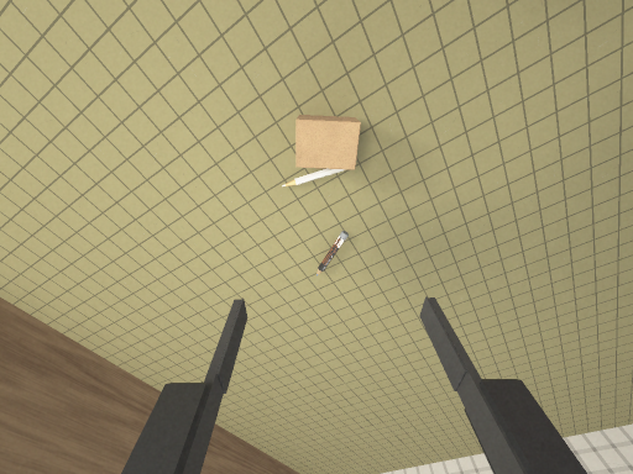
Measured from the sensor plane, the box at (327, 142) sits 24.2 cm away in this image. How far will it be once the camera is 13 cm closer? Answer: 11.2 cm.
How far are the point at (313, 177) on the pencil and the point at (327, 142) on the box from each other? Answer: 6.3 cm.
